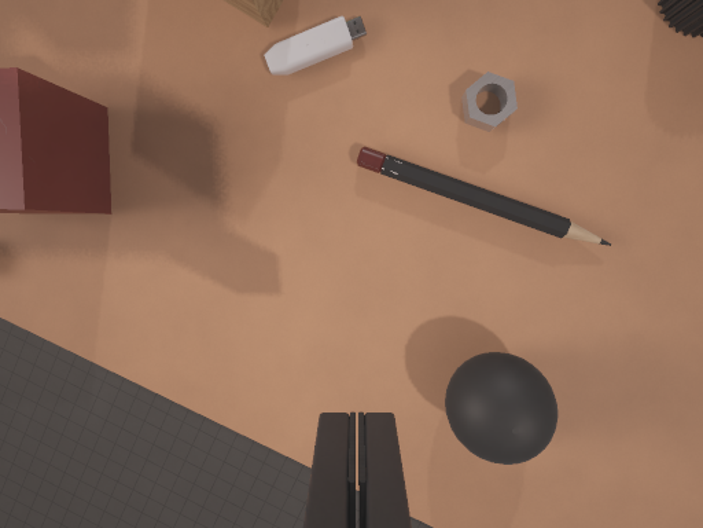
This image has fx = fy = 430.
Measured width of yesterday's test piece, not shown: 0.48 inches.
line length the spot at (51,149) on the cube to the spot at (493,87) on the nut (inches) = 7
